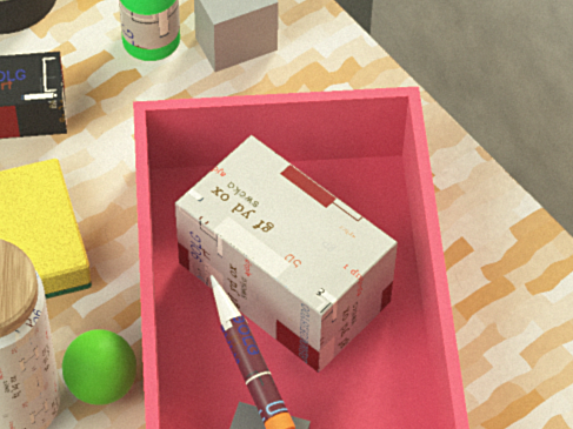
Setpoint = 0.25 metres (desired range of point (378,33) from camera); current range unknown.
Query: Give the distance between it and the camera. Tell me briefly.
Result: Around 2.19 metres.
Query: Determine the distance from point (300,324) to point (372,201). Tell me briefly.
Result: Estimated: 0.15 metres.
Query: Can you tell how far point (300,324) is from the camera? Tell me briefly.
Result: Roughly 1.31 metres from the viewpoint.
